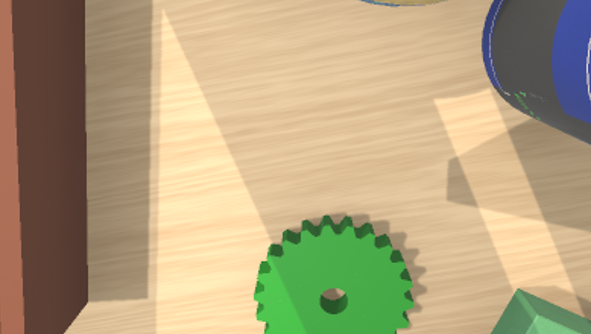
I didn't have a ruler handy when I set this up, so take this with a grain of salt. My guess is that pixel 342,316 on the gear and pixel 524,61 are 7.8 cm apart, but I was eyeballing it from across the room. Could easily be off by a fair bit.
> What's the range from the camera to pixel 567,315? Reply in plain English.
22.5 cm.
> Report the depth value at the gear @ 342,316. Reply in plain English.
Estimated at 22.3 cm.
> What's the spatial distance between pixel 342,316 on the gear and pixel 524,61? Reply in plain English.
It's about 10.8 cm.
